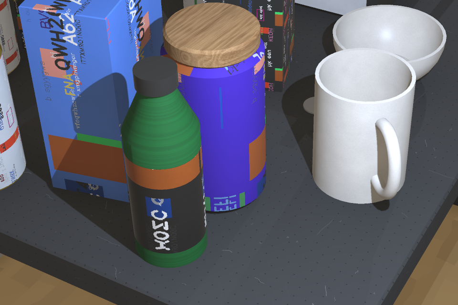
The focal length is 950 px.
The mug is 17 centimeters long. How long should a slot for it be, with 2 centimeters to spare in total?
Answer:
19 centimeters
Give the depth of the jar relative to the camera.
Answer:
94 centimeters
